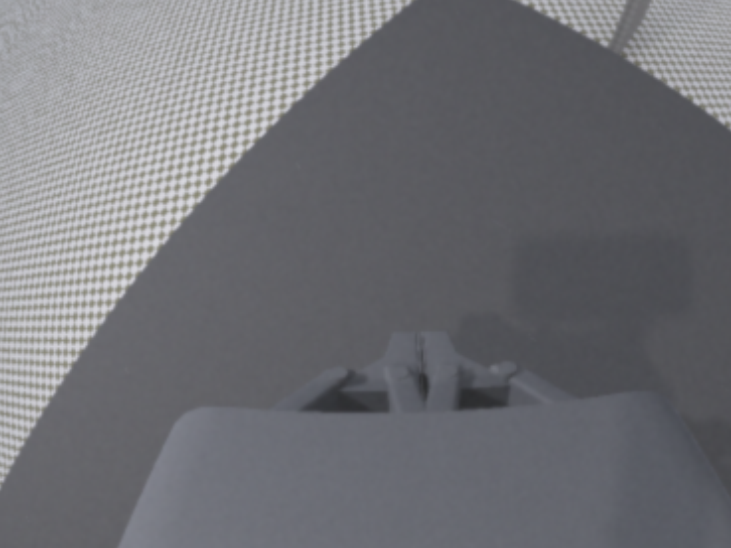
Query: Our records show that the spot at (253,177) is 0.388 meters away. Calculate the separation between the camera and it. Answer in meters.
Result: 0.388 meters
